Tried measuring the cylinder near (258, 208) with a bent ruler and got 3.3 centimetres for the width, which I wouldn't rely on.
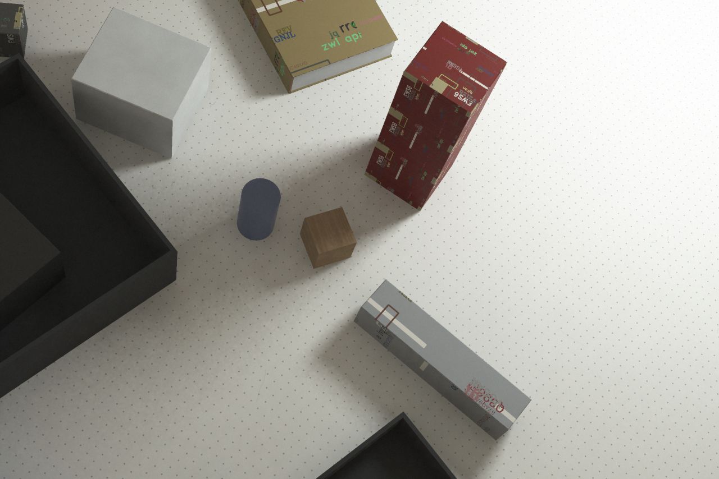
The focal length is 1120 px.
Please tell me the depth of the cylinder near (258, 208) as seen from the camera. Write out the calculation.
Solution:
Physical span ≈ 3.7 cm
Opposite edges: (239, 205), (277, 213)
Apparent span = √((277 - 239)² + (213 - 205)²) = 39 px
Distance from the camera = focal length · physical span / apparent span = 1120 · 3.7 / 39 = 106.3 cm
